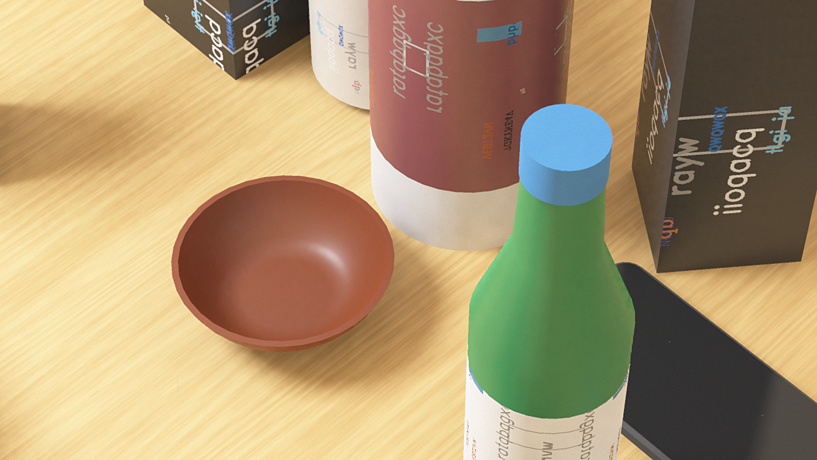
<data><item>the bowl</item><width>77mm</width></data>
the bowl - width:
77mm
